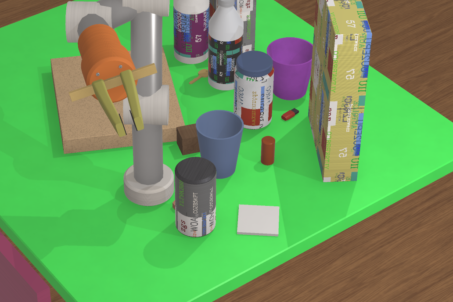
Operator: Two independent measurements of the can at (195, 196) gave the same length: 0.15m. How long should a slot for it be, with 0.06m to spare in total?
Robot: 0.21m.
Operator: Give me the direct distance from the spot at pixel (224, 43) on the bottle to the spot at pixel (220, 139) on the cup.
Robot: 0.3m.
